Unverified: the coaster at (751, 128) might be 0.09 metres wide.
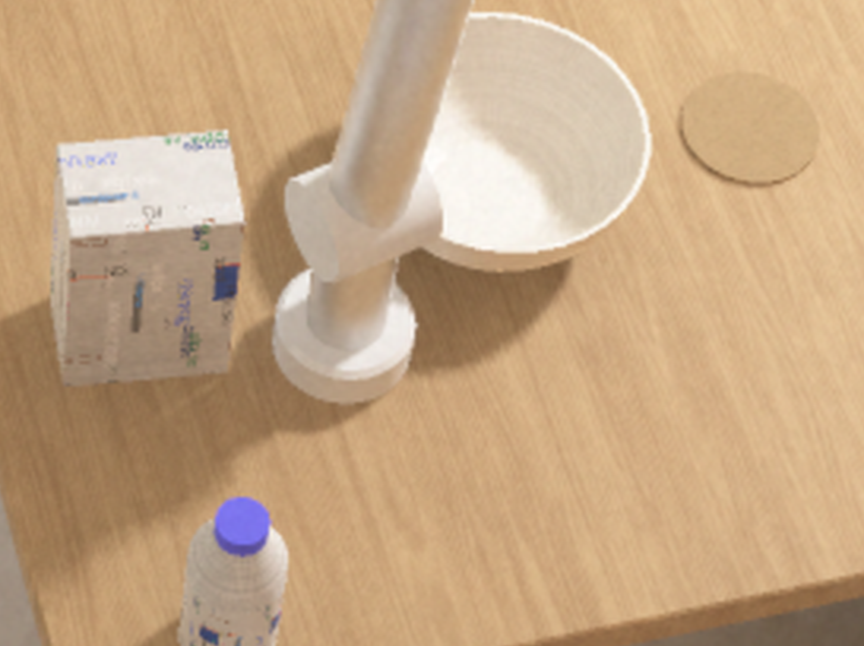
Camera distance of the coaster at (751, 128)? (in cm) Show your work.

Actual size ≈ 8.7 cm
Edges: (682, 129), (818, 129)
Size in pixels = 818 - 682 = 136 px
Focal length ≈ 3570 px
Distance = focal length · actual size / size in pixels = 3570 · 8.7 / 136 = 228.4 cm
